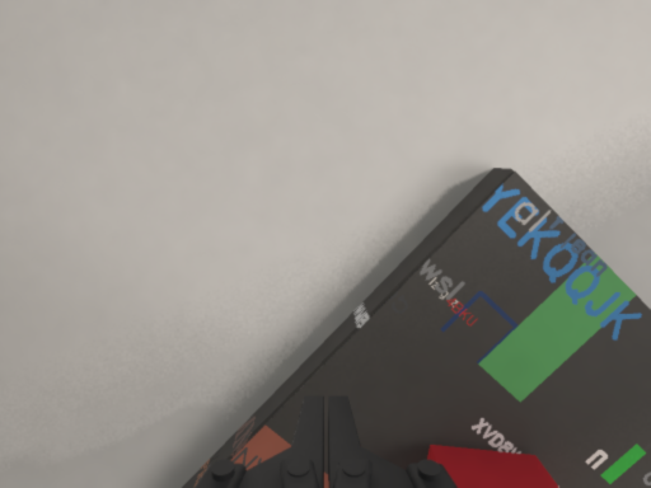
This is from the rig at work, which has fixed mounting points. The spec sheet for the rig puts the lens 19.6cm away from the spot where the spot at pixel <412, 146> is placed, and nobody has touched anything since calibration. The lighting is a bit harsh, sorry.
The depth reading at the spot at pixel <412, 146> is 19.6cm.
